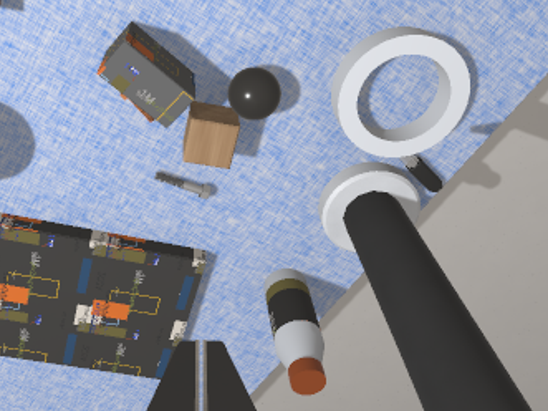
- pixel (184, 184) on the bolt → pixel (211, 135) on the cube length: 7.4 centimetres
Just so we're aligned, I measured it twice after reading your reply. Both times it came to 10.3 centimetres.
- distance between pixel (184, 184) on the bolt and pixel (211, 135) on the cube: 10.3 centimetres
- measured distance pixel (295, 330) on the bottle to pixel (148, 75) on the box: 35.9 centimetres
